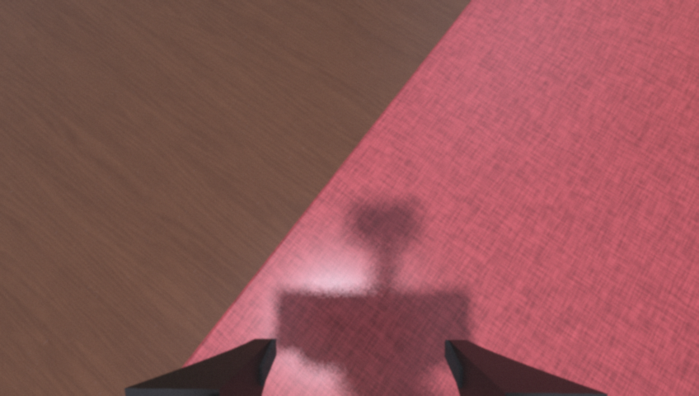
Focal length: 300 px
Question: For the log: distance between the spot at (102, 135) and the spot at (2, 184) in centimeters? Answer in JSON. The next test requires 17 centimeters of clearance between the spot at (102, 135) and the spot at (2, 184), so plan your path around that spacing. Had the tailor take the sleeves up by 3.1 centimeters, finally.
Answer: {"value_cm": 36.2}

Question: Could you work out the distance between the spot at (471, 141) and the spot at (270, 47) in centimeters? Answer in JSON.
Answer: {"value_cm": 113.9}

